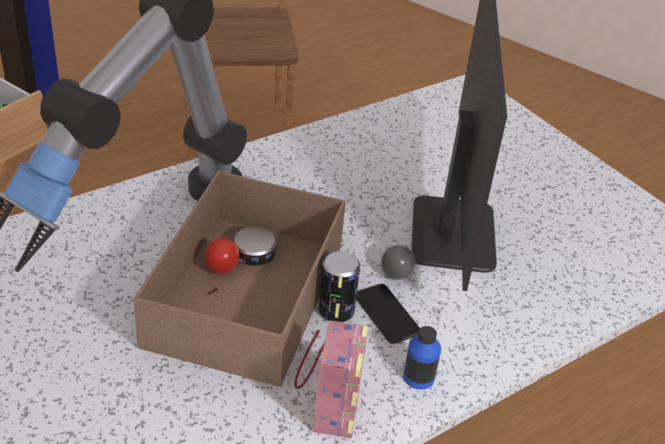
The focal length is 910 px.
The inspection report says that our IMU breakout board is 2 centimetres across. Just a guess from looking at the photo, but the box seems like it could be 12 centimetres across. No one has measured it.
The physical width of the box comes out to 6 centimetres.
